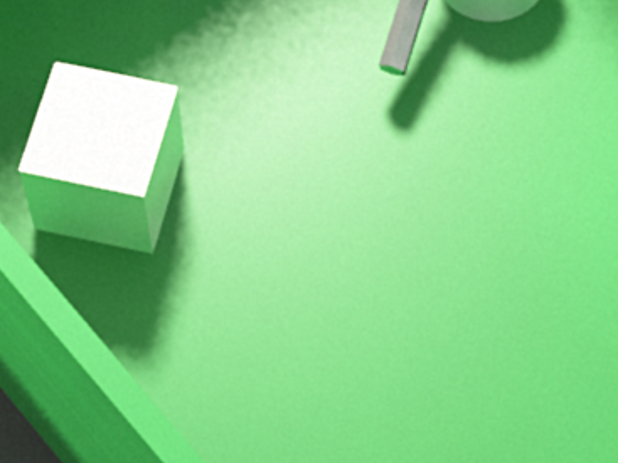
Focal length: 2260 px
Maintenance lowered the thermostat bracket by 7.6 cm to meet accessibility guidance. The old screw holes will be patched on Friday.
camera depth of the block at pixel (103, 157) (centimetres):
64.3
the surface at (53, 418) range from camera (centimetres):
61
